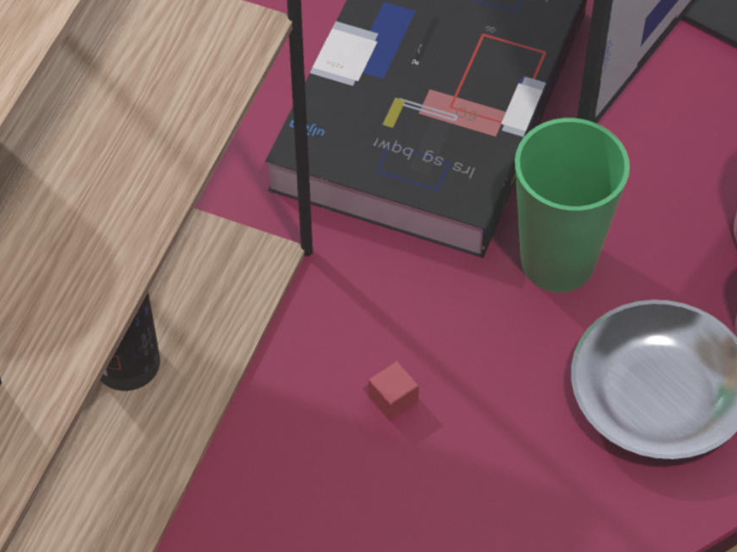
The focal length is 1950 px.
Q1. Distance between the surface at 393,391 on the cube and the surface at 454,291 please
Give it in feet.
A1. Roughly 0.3 feet.

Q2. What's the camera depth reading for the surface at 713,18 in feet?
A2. Roughly 4.6 feet.

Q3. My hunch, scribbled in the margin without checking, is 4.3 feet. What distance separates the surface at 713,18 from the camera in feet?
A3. Roughly 4.6 feet.

